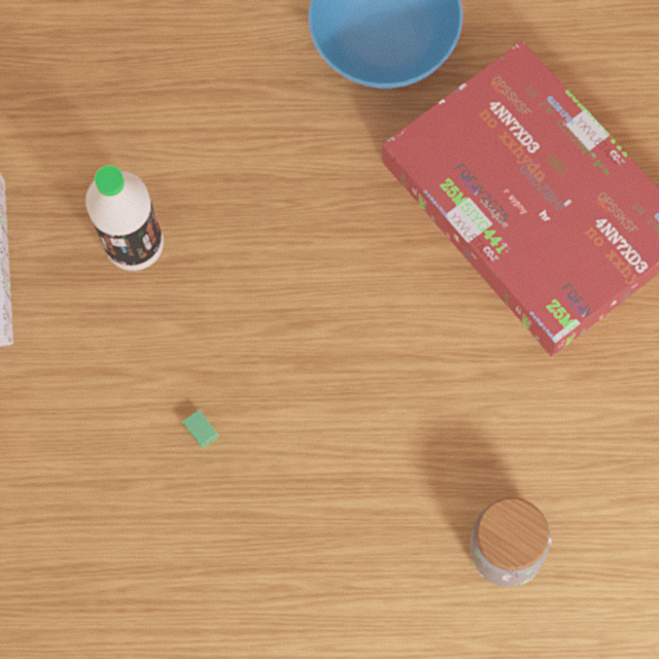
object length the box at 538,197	0.3 meters
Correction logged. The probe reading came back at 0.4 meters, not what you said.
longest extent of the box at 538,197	0.4 meters
